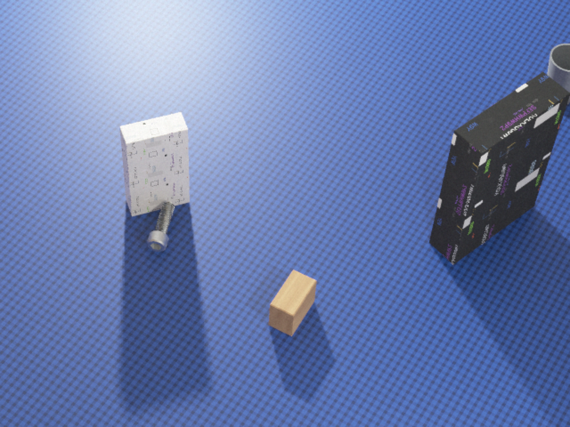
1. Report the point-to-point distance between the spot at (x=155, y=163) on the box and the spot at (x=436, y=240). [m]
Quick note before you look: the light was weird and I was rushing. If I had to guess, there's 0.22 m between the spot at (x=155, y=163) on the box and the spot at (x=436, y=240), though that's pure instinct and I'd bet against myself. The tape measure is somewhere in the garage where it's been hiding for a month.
About 0.46 m.
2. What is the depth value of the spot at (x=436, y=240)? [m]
About 2.07 m.
